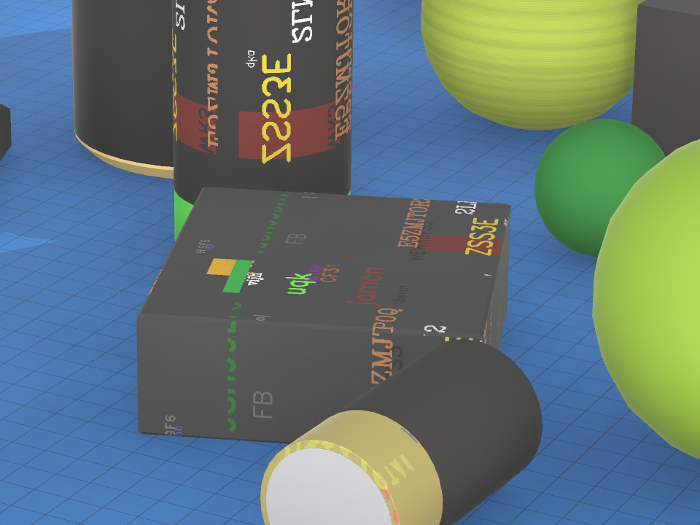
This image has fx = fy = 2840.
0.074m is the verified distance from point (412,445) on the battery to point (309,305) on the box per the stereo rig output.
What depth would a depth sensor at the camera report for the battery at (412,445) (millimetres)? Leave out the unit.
566
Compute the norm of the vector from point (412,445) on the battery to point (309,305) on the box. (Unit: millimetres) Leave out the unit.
74
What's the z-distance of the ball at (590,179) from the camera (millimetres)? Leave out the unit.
721
